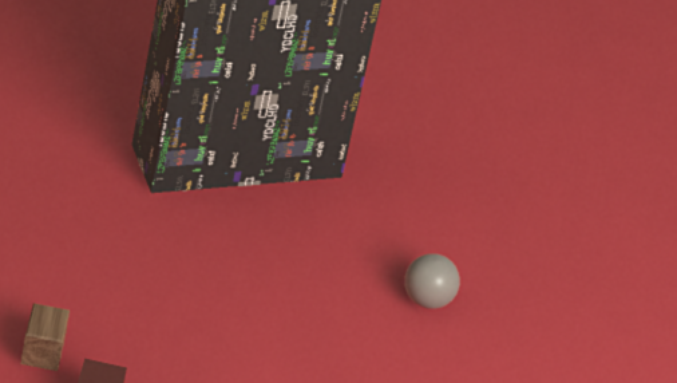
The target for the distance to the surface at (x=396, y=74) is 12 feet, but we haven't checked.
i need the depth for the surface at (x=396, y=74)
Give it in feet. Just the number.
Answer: 11.2
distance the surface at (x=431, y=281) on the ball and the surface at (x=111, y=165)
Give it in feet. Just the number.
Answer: 0.9
